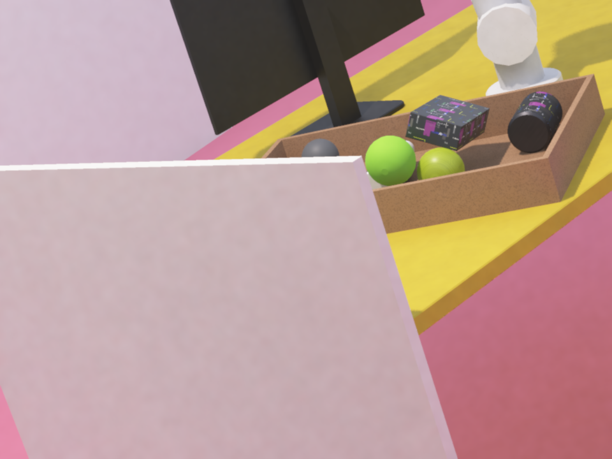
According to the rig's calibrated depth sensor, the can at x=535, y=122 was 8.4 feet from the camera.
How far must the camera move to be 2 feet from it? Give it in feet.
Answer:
6.4
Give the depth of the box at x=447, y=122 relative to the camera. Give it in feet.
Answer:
8.3
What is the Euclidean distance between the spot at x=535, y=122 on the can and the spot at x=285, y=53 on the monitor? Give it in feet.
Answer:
1.5
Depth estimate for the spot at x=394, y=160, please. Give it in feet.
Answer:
8.2
